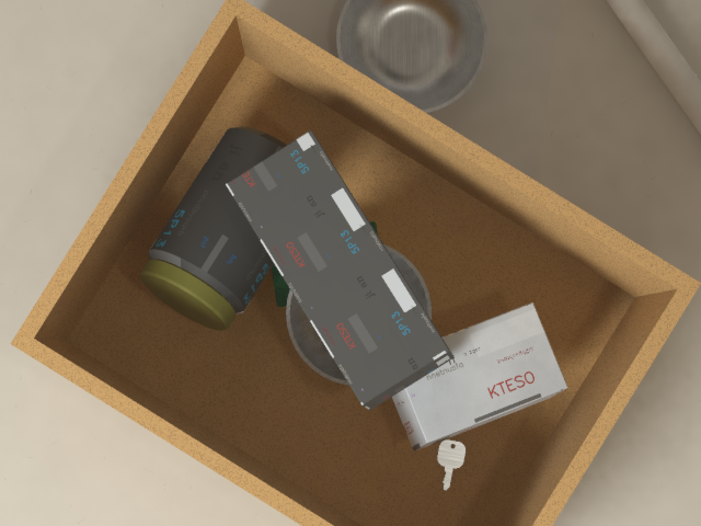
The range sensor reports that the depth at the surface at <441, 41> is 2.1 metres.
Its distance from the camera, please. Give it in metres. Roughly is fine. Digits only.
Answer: 2.1
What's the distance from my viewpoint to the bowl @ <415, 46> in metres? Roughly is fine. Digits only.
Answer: 2.1
